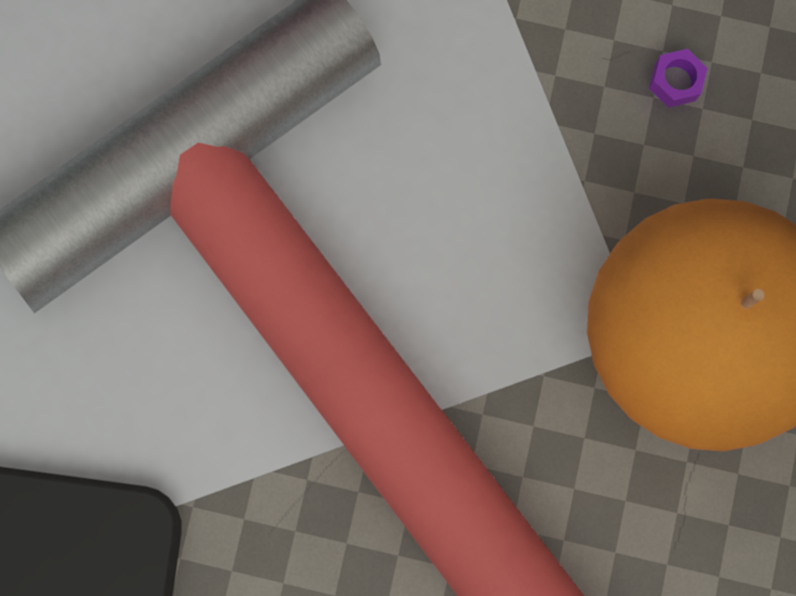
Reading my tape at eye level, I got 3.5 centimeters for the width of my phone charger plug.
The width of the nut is 1.4 centimeters.
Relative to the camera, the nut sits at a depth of 45.4 centimeters.
